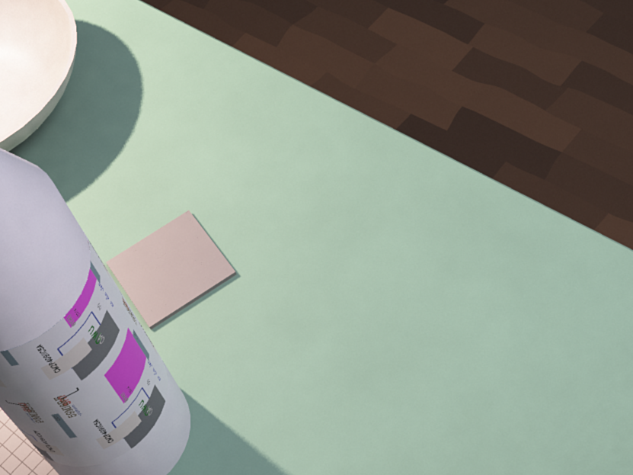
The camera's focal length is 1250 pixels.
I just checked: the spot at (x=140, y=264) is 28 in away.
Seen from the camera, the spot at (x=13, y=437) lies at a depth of 26.2 in.
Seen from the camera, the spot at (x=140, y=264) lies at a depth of 28 in.
